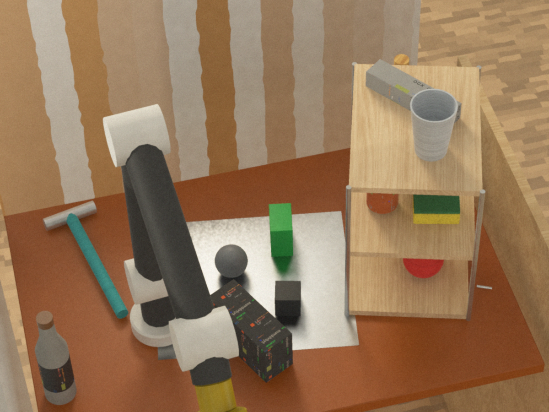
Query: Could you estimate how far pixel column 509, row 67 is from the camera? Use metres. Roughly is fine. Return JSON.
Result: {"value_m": 4.8}
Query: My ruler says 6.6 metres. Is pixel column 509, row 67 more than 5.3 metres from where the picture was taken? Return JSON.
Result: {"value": true}
